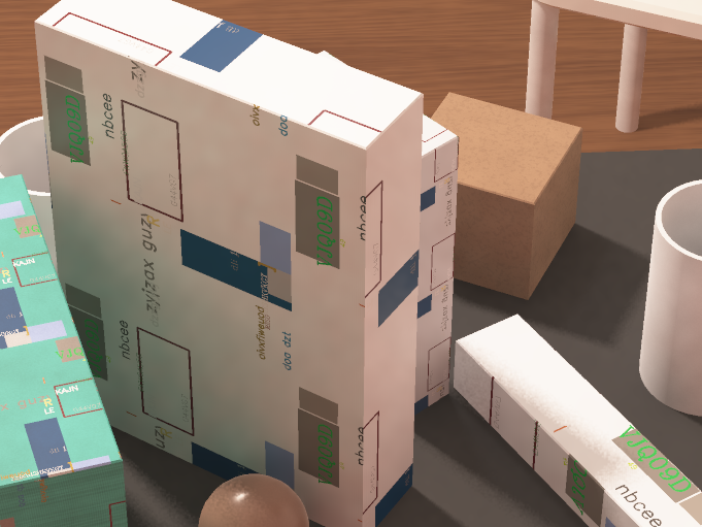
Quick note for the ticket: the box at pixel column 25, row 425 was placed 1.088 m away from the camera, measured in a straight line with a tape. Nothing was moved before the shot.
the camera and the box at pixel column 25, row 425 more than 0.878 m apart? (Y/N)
Y
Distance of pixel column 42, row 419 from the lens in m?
1.091
